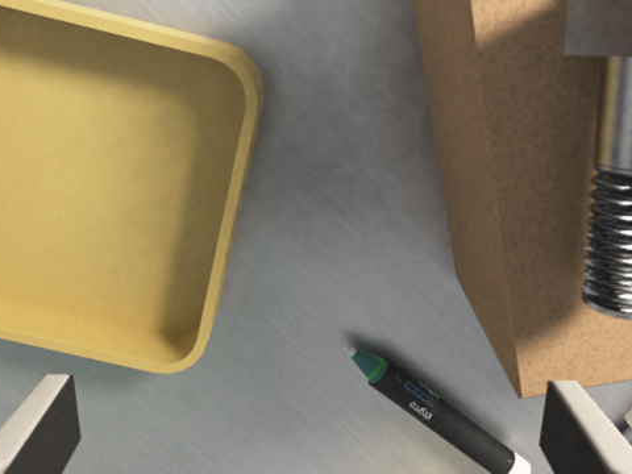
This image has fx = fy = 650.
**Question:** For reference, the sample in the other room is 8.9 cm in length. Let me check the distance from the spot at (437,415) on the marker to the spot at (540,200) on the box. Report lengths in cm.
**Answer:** About 13.4 centimetres apart.

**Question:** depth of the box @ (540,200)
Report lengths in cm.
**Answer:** 15.8 centimetres from the camera.

